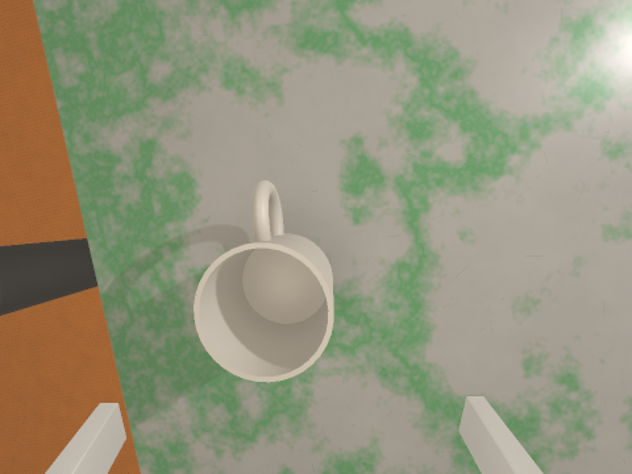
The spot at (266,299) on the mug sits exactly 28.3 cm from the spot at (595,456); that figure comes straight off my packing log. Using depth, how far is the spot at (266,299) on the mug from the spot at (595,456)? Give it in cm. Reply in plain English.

From what you told me, 28.3 cm.

